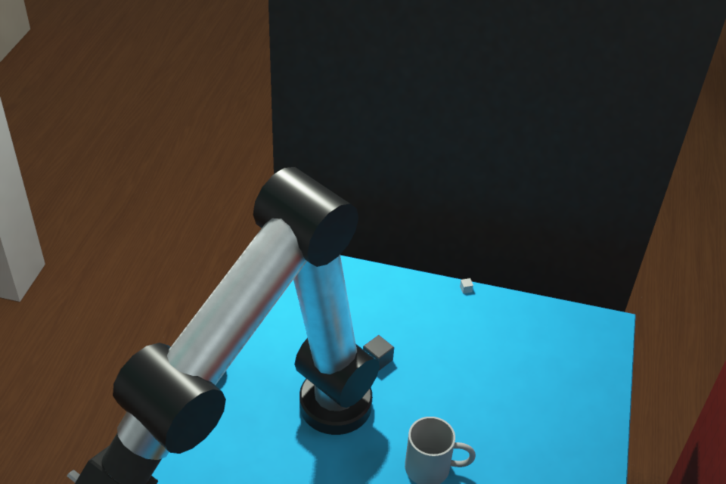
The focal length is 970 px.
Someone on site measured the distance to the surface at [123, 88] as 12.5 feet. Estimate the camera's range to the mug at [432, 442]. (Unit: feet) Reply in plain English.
The mug at [432, 442] is at a depth of 5.4 feet.
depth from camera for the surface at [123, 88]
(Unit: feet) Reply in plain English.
Measured from the camera, the surface at [123, 88] is 12.5 feet away.
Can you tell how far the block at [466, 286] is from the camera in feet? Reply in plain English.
The distance from the camera to the block at [466, 286] is 6.2 feet.
